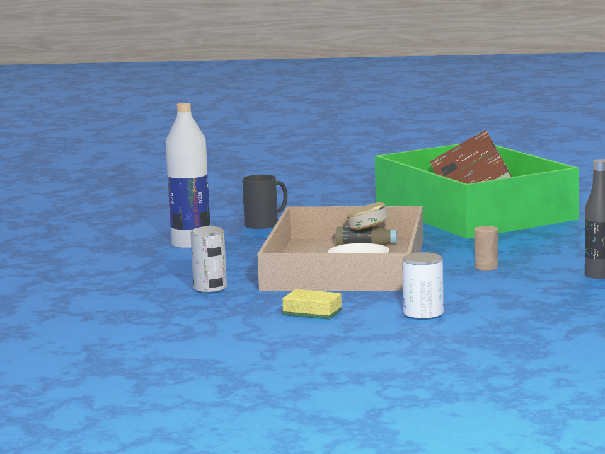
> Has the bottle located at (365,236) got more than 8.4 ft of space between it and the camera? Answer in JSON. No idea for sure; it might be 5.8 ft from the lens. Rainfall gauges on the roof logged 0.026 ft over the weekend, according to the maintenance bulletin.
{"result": true}
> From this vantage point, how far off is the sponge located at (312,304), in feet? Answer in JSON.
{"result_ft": 9.5}
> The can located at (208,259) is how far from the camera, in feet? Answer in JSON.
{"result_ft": 10.1}
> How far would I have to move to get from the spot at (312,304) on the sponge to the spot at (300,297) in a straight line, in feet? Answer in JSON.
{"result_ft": 0.1}
